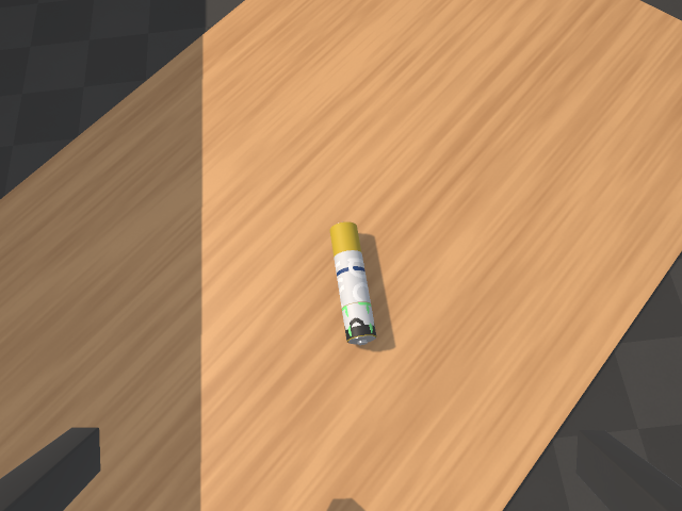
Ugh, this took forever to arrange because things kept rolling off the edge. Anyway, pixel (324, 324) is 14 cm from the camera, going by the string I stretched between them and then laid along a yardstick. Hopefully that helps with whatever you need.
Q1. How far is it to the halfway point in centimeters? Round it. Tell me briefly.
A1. Going by the figure you gave, it's 7 cm.

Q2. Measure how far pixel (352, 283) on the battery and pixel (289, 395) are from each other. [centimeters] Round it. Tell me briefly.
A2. I get 3 cm.

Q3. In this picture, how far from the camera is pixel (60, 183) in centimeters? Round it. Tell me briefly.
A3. It's 16 cm away.

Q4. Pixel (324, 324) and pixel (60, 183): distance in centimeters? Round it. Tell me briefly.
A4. It comes to 9 cm.

